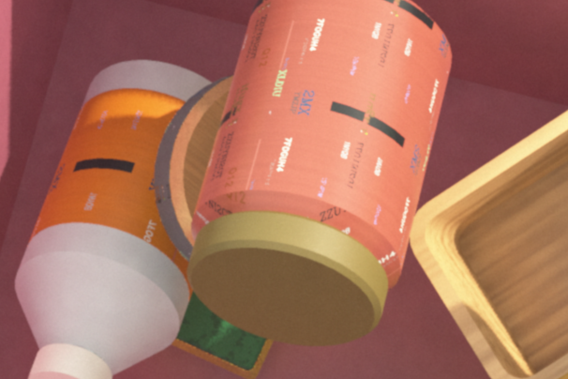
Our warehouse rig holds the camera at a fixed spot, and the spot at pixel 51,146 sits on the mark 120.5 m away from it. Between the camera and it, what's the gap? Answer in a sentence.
It looks closer to 120.5 cm, so I'd double-check that 120.5 m.
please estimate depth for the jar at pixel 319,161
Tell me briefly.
Roughly 95.7 cm from the viewpoint.
